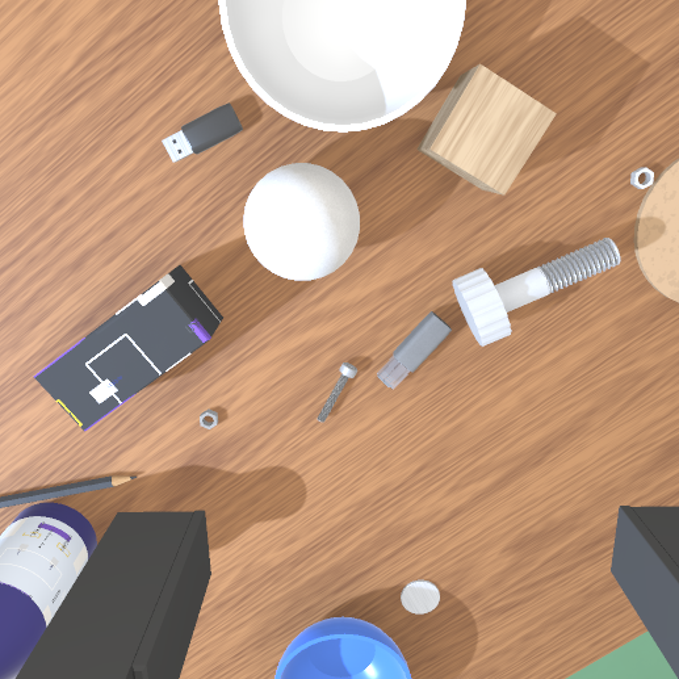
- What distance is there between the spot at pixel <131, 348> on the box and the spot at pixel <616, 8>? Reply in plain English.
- As the crow flies, the spot at pixel <131, 348> on the box to the spot at pixel <616, 8> is 0.291 m.
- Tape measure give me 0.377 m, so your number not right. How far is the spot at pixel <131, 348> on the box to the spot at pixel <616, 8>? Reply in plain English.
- The vector from the spot at pixel <131, 348> on the box to the spot at pixel <616, 8> has a length of 0.377 m.
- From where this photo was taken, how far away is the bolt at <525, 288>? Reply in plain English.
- The z-distance from the camera to the bolt at <525, 288> is 0.403 m.
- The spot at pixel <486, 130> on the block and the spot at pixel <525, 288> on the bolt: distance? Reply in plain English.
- Measured in 3D, the distance from the spot at pixel <486, 130> on the block to the spot at pixel <525, 288> on the bolt is 0.107 m.
